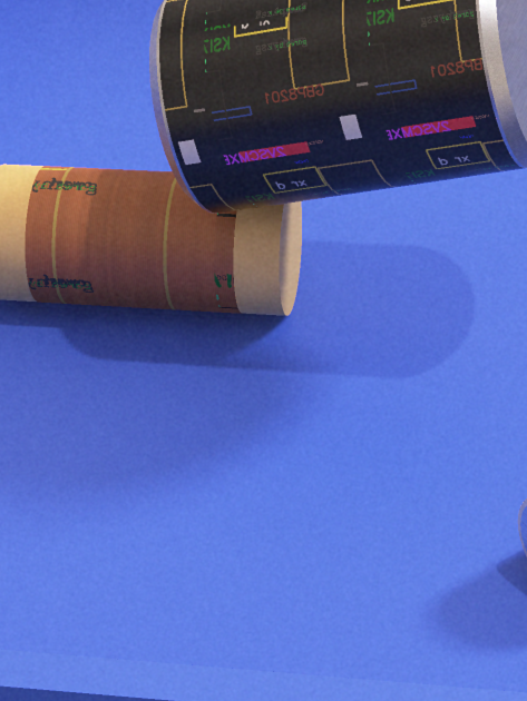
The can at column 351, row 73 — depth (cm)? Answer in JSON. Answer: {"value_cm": 78.9}
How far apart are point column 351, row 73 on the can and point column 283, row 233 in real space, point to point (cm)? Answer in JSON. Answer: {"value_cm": 8.6}
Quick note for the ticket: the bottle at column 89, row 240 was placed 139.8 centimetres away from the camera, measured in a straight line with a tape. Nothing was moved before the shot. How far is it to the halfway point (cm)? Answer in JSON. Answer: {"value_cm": 69.9}
